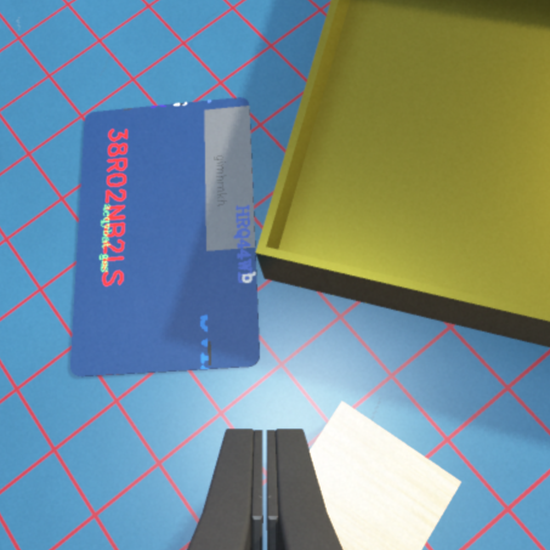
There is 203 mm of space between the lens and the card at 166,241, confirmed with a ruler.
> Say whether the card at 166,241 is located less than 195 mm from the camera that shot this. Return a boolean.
False
